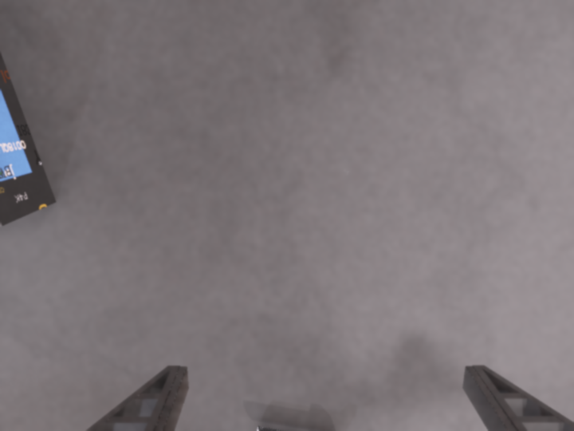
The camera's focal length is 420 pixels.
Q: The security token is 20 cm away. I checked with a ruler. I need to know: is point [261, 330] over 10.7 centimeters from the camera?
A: Yep.
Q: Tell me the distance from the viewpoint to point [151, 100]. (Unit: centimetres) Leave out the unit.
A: 14
